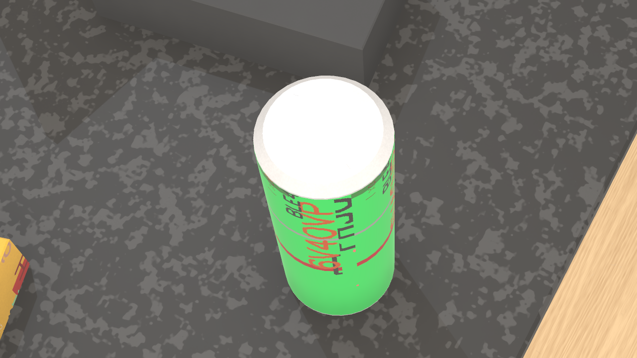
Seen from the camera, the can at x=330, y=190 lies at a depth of 37.2 centimetres.
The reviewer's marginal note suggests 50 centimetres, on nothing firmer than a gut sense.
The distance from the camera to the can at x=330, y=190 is 37.2 centimetres.
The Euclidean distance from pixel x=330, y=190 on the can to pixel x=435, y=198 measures 15.2 centimetres.
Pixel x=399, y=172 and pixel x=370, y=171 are 14.9 centimetres apart.
